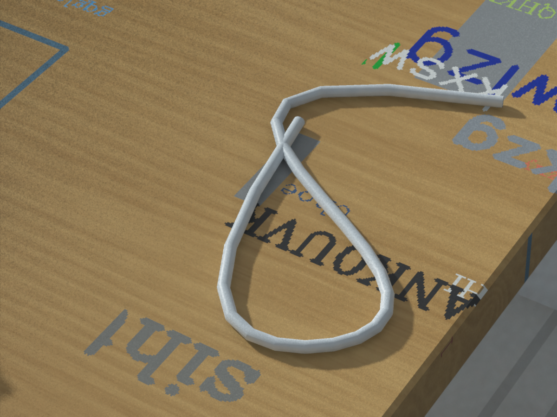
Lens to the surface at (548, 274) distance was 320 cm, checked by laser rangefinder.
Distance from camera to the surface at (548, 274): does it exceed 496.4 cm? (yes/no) No.
